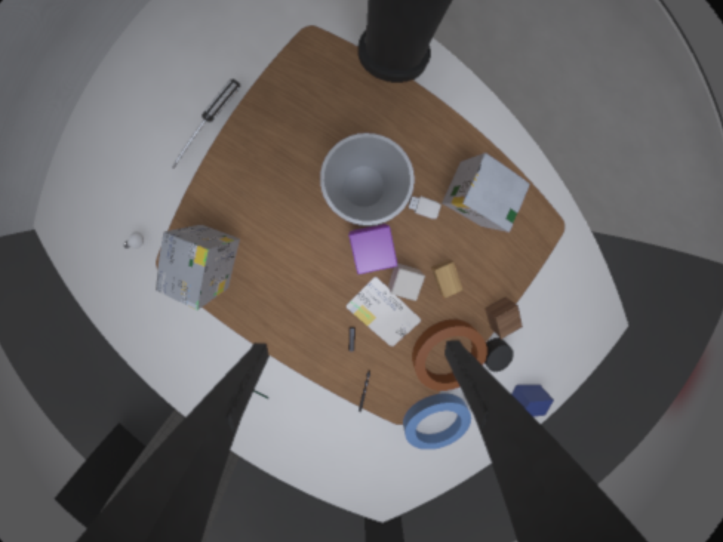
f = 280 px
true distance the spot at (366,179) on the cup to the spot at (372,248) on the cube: 8.4cm
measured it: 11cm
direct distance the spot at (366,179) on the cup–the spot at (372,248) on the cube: 11cm
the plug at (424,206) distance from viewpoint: 40.6cm
